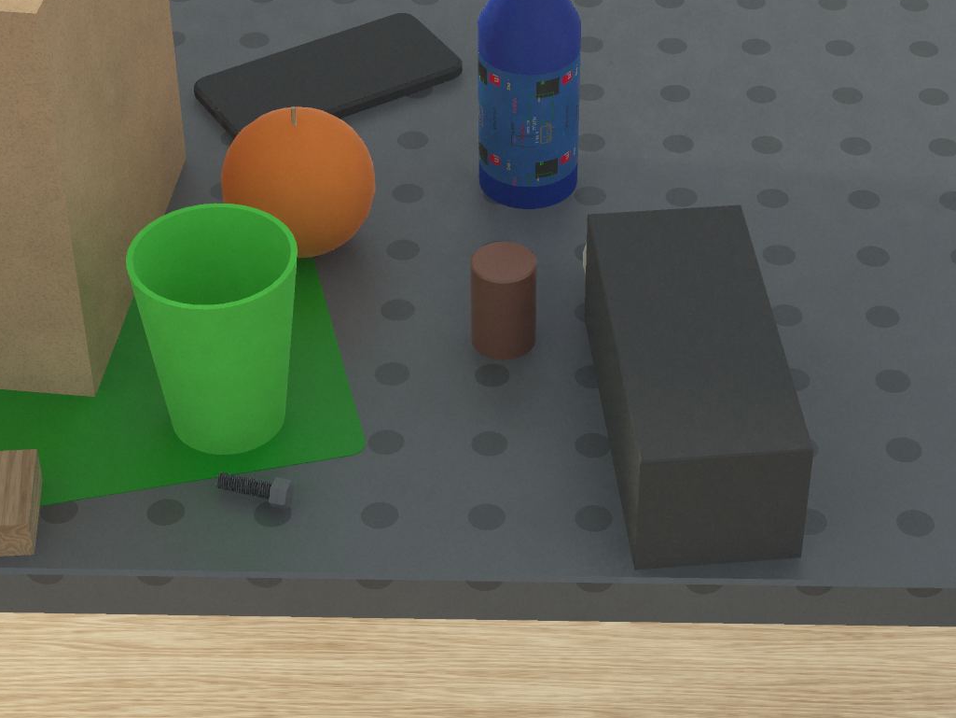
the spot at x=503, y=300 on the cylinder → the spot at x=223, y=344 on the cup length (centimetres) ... 15
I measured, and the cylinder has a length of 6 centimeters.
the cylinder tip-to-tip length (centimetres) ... 6
